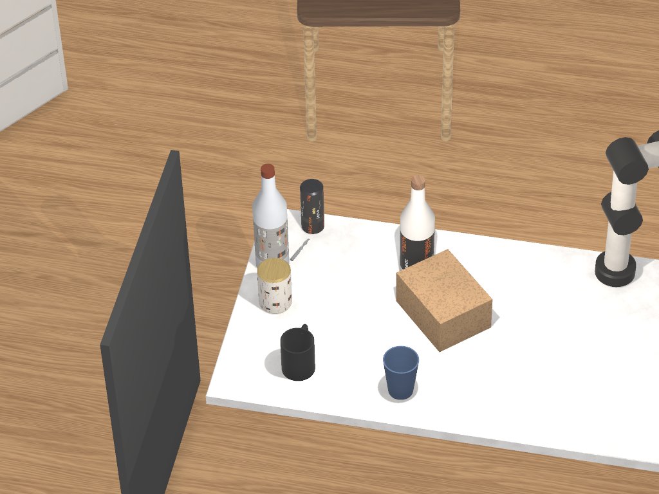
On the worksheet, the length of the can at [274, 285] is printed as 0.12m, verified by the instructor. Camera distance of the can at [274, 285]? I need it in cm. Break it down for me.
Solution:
Physical size = 12.0 cm, as given
Endpoints: (273, 258), (276, 312)
Size in the image = √((276 − 273)² + (312 − 258)²) = 54 px
Focal length ≈ 2200 px
Depth = focal length × physical size ÷ size in the image = 2200 × 12.0 ÷ 54 = 488.9 cm
